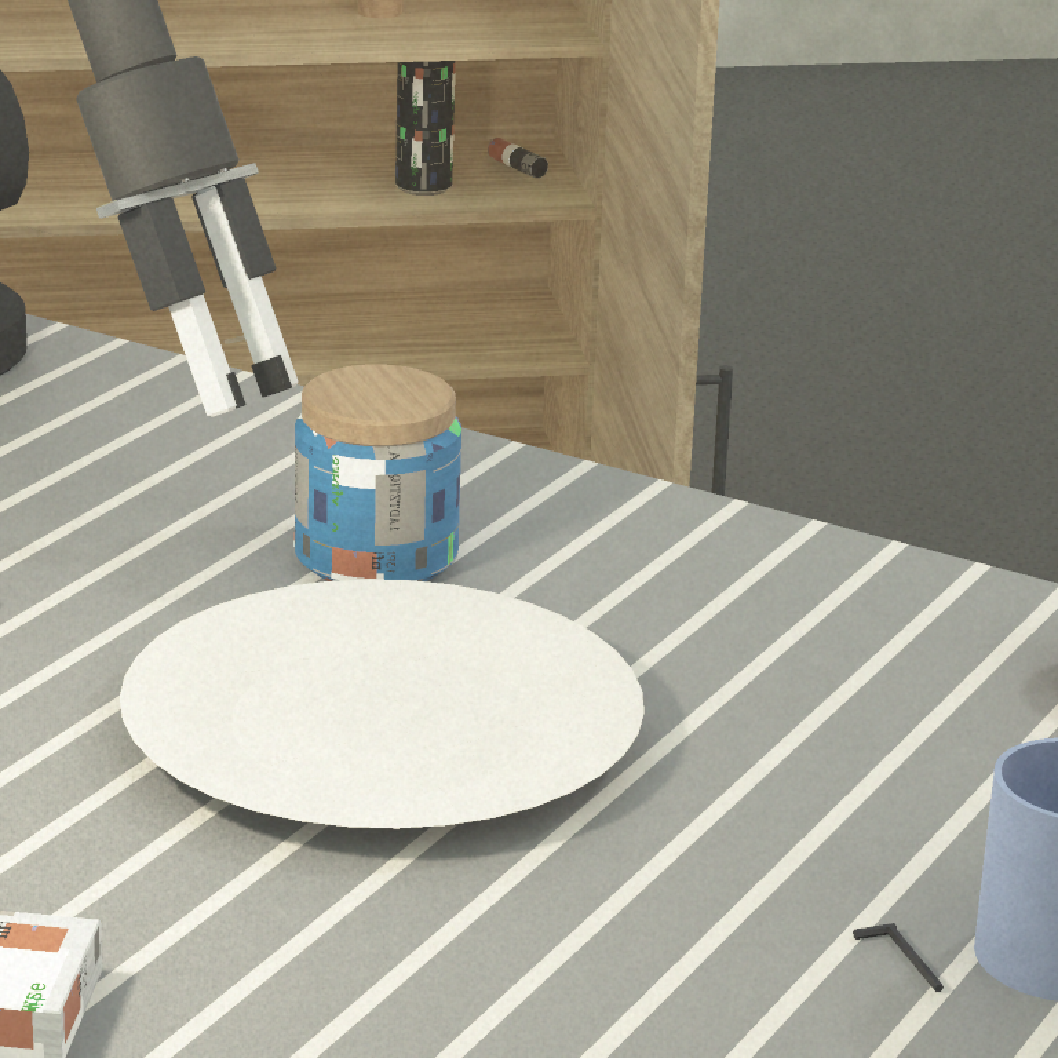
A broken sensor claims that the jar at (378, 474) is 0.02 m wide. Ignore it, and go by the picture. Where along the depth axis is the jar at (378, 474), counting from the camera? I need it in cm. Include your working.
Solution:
Real size ≈ 8.7 cm
Edges: (295, 472), (459, 472)
Size in the image = 459 - 295 = 164 px
Focal length ≈ 3030 px
Distance = focal length × real size / size in the image = 3030 × 8.7 / 164 = 160.7 cm
